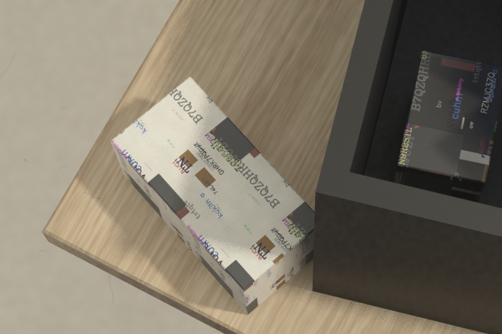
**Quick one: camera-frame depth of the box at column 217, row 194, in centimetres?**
85.6 cm

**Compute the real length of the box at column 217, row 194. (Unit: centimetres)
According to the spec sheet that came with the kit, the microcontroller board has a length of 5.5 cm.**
13.5 cm

